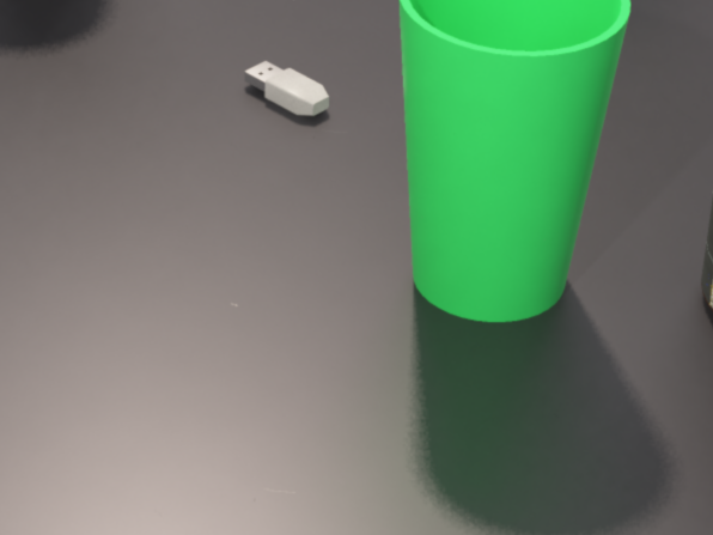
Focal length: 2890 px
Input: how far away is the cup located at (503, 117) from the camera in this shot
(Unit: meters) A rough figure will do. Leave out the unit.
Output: 0.95
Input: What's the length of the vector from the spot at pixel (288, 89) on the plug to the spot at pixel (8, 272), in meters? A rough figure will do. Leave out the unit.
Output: 0.15
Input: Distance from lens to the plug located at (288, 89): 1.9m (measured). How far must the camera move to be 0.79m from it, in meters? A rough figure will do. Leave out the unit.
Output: 1.11
